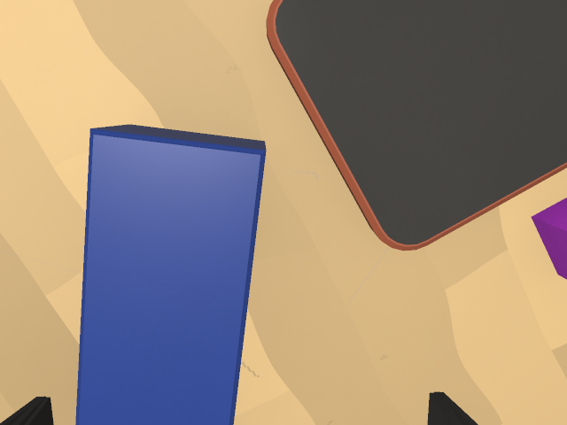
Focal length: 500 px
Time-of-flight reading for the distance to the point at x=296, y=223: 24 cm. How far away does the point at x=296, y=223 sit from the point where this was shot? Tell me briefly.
Using the given value, 24 cm.
